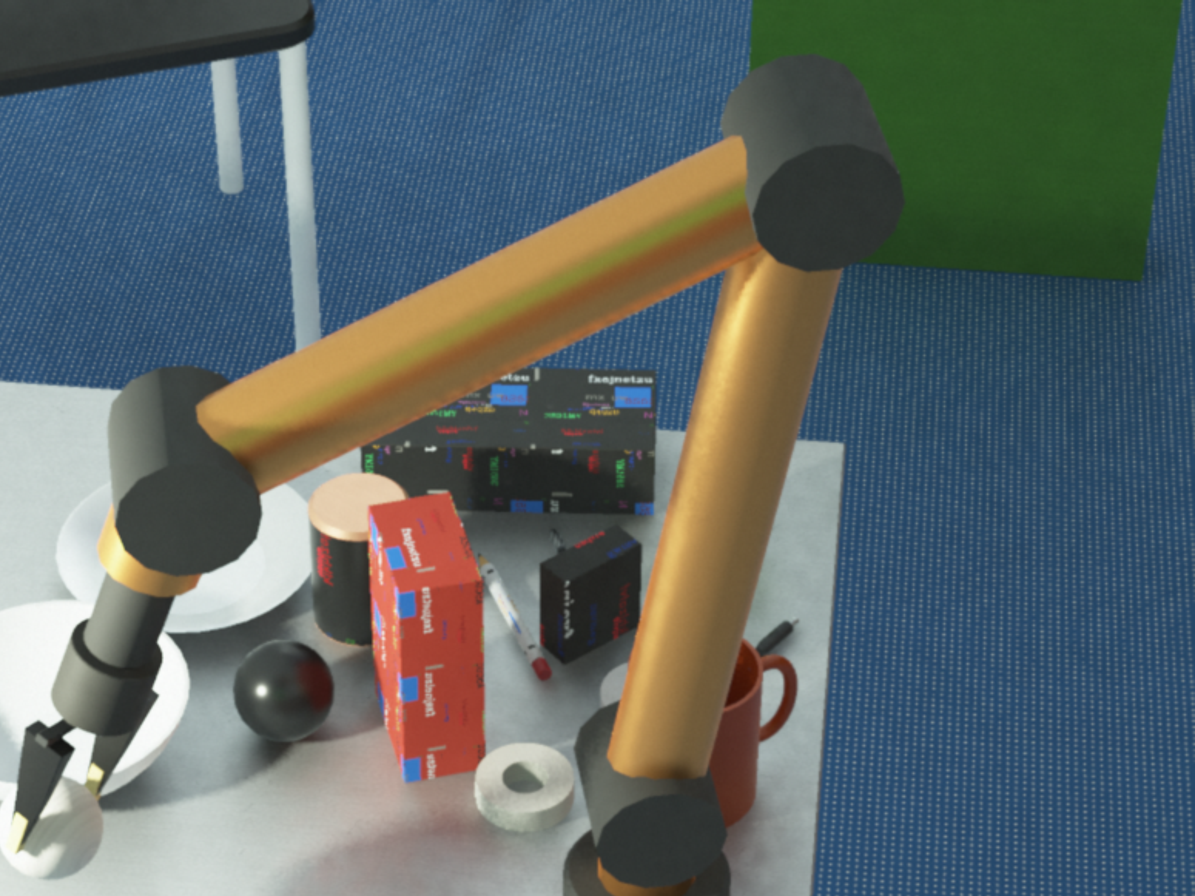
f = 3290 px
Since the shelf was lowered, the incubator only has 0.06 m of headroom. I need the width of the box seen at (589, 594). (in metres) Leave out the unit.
0.08

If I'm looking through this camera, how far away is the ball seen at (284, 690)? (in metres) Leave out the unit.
2.28

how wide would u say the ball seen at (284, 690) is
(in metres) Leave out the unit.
0.07

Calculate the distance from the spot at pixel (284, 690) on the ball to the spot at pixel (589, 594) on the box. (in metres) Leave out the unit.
0.24

